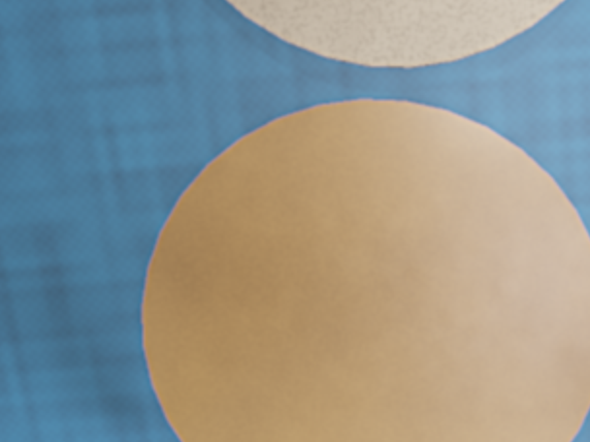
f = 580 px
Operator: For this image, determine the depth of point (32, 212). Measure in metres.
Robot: ~0.141 m
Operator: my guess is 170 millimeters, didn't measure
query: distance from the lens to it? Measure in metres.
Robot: ~0.141 m
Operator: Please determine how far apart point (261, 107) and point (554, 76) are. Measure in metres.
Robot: ~0.061 m
